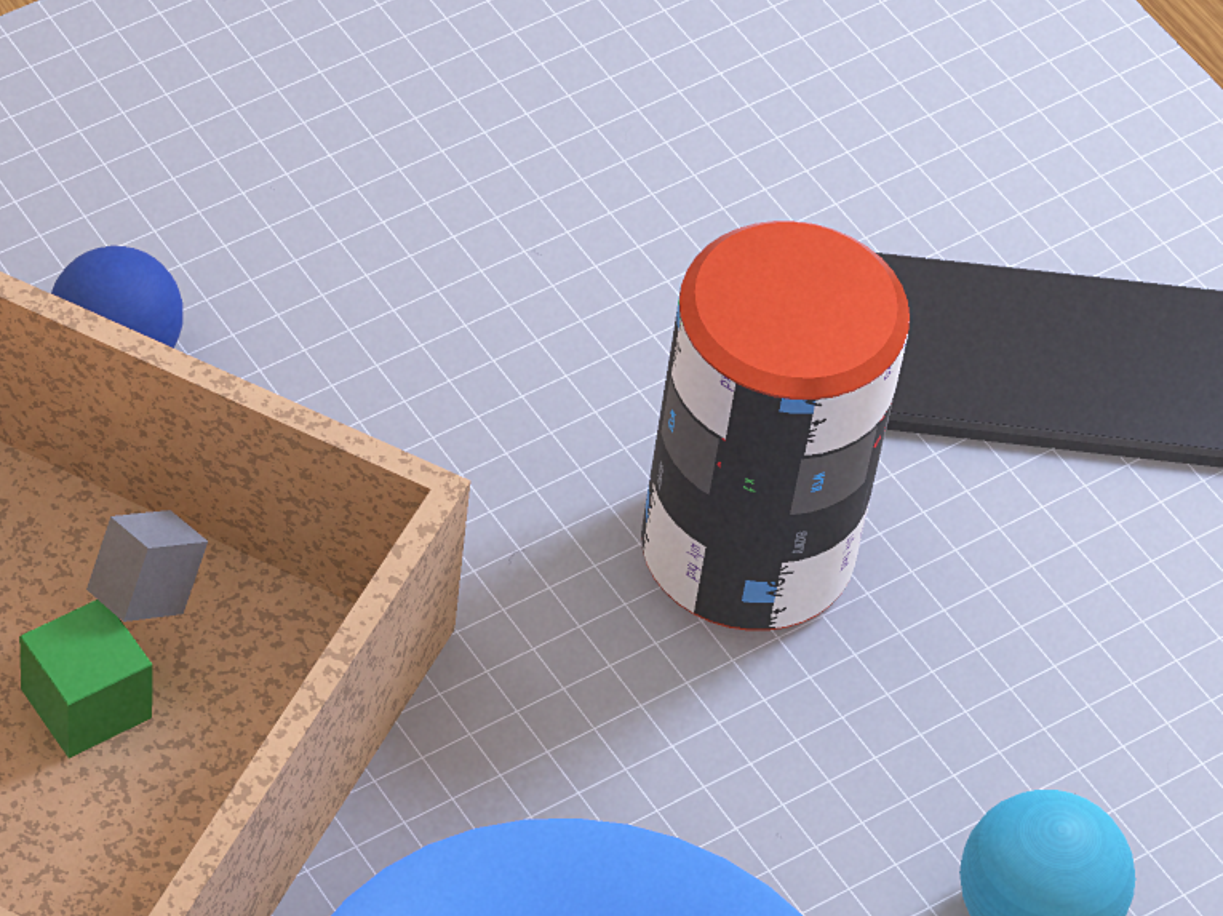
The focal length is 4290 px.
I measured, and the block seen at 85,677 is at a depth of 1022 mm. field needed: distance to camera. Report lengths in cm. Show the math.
Depth ≈ 102.2 cm (from the question)
Answer: 102.2 cm
